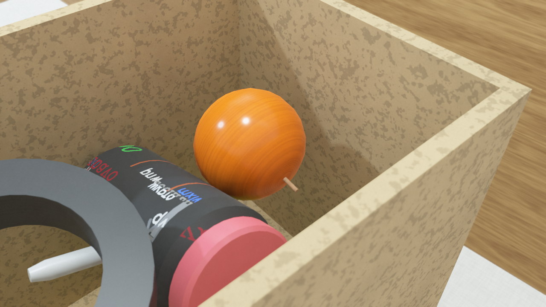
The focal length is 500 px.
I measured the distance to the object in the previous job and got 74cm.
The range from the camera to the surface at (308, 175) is 36cm.
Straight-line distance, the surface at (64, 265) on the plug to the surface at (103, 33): 13cm.
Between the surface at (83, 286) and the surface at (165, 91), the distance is 16cm.
